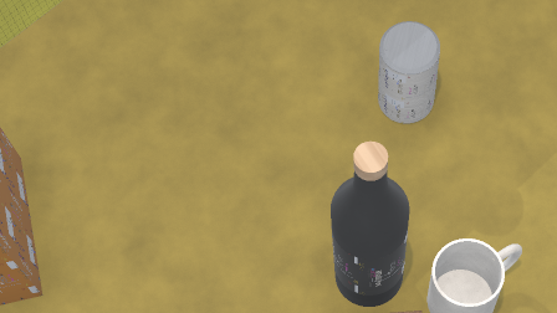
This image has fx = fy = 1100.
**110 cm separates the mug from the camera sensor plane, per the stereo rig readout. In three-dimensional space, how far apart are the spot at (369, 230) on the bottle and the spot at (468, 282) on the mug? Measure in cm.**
20.7 cm

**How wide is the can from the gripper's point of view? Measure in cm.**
5.6 cm

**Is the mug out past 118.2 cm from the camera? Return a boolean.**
false

